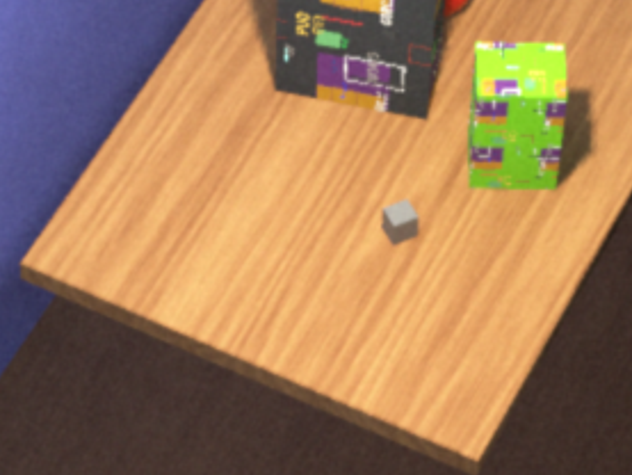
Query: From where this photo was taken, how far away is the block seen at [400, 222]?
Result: Approximately 3.36 m.
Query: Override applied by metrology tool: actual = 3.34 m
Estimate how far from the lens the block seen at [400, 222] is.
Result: 3.34 m.
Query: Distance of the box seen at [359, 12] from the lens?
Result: Approximately 3.35 m.
